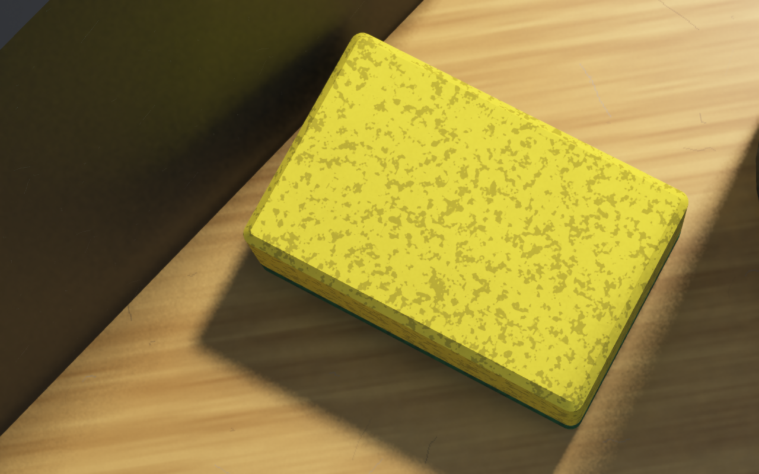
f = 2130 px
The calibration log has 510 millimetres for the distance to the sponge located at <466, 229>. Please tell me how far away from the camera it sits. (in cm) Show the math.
Depth = 51.0 cm (as stated)
No estimate is needed, so the answer is 51.0 cm.
